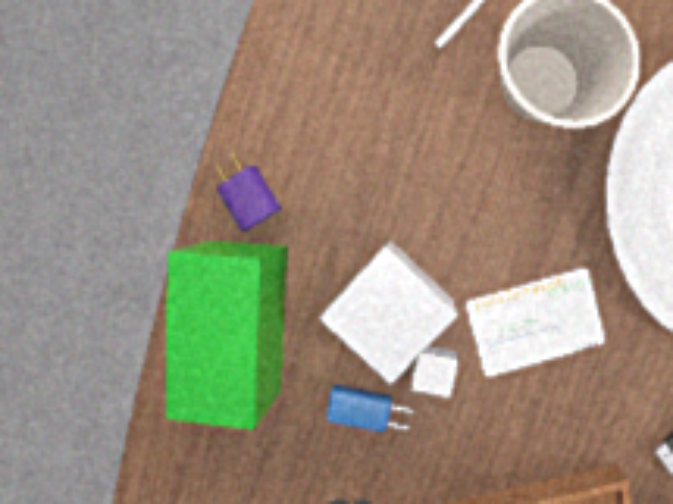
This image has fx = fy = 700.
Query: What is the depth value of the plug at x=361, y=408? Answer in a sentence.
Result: The camera sees the plug at x=361, y=408 at a depth of 46.3 centimeters.
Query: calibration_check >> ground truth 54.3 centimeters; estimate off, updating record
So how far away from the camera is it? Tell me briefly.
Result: The camera depth at the plug at x=361, y=408 is 54.3 centimeters.
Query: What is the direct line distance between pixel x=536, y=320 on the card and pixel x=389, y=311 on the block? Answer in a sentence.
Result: From pixel x=536, y=320 on the card to pixel x=389, y=311 on the block it is 13.4 centimeters.
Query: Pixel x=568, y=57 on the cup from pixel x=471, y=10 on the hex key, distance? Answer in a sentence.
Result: From pixel x=568, y=57 on the cup to pixel x=471, y=10 on the hex key it is 8.4 centimeters.
